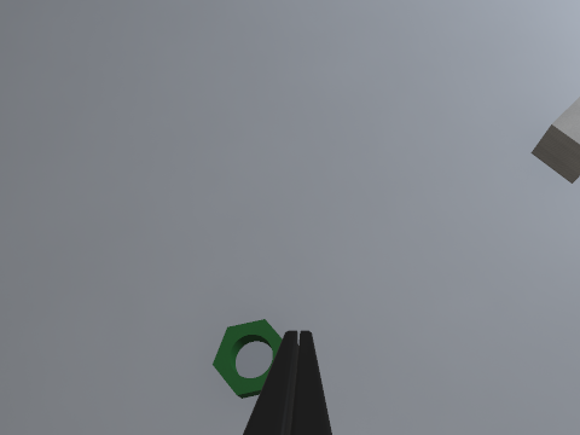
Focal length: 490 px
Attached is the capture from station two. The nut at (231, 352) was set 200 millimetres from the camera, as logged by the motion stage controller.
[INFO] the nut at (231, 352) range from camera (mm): 200
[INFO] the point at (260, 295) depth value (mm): 223
